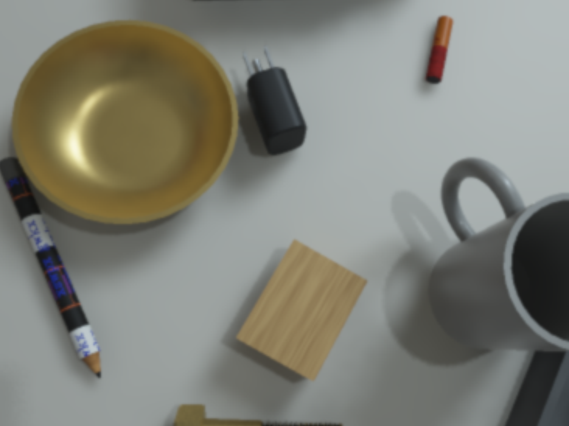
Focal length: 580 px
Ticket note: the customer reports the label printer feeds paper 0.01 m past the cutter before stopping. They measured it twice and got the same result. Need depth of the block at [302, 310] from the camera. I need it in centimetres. Looks like 30 cm.
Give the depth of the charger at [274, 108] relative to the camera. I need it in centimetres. It's about 31.5 cm away.
